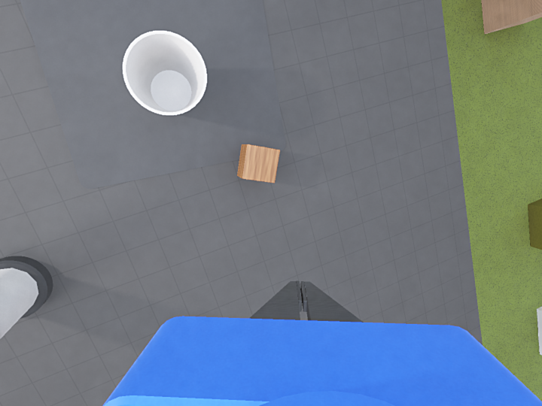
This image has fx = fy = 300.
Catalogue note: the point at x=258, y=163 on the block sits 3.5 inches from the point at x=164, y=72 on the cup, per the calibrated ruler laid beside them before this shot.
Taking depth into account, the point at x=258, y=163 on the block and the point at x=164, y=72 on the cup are 3.5 inches apart.
